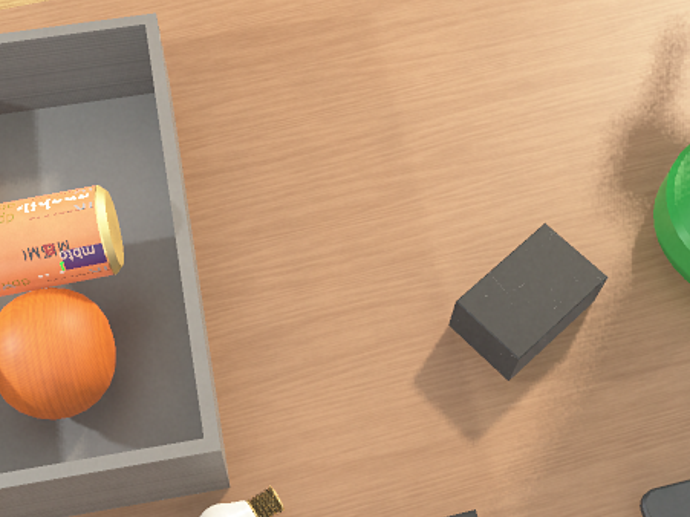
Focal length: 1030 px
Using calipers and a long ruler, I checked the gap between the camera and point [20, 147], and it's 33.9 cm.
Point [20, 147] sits 33.9 cm from the camera.
